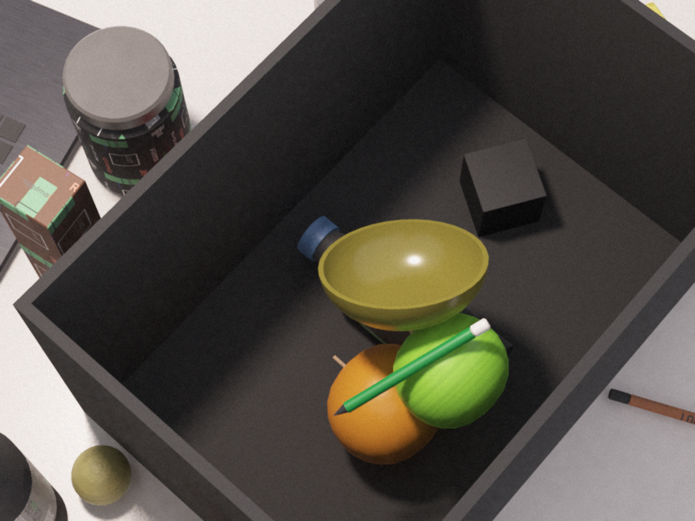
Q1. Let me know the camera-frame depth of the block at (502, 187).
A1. About 993mm.

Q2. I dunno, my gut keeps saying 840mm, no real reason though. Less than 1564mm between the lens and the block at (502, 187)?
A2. Yes.

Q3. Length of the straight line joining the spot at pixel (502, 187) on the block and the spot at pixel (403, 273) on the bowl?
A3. About 130mm.

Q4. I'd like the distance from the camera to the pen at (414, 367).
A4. About 836mm.

